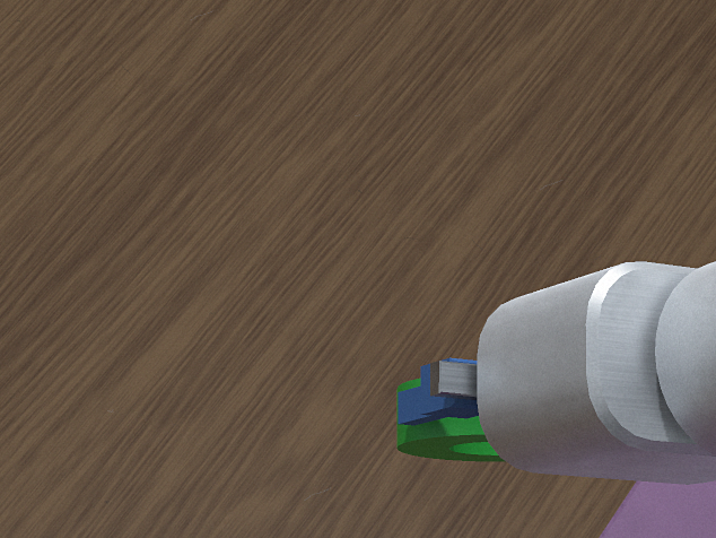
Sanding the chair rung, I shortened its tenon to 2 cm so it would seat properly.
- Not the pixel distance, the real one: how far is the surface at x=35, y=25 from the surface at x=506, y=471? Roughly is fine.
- Roughly 62 cm.
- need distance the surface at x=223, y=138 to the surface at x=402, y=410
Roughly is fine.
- Roughly 134 cm.
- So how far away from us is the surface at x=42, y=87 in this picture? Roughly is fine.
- Roughly 207 cm.
